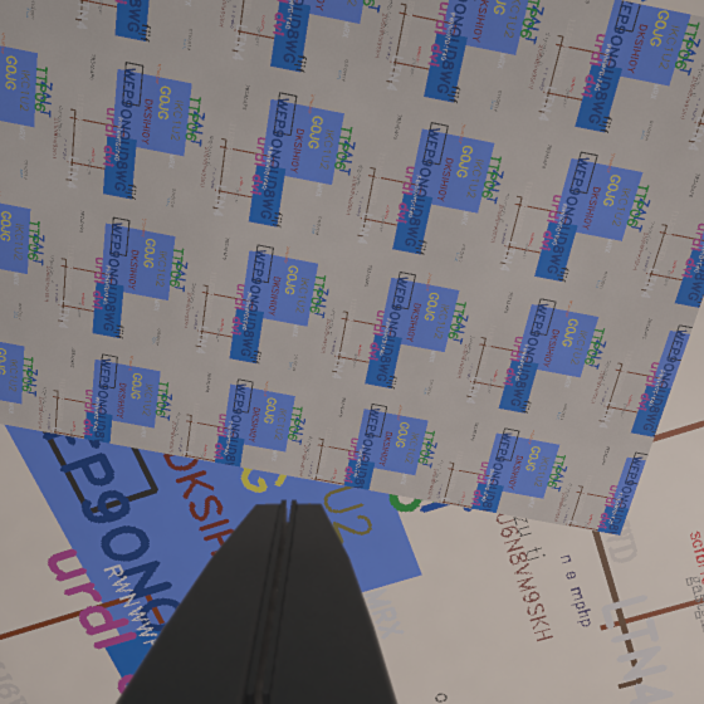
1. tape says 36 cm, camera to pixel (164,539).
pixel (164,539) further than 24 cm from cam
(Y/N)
Y
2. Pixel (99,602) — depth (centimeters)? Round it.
Depth: 37 cm.
